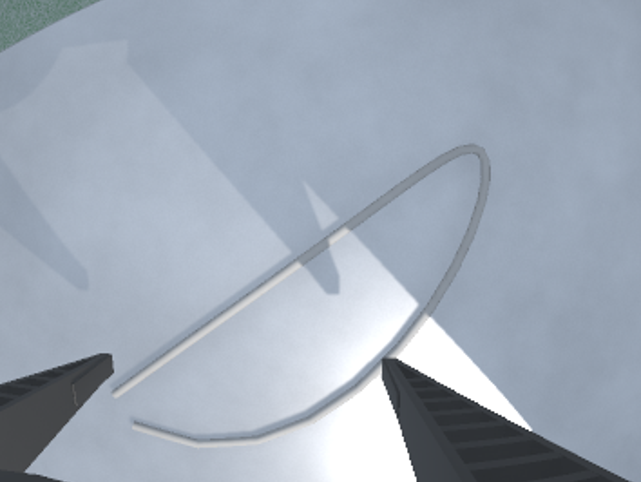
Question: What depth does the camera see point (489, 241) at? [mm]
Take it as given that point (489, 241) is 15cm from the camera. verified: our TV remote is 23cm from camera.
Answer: 150 millimetres

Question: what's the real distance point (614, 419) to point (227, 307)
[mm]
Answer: 152 millimetres

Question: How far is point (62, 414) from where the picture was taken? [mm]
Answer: 95 millimetres

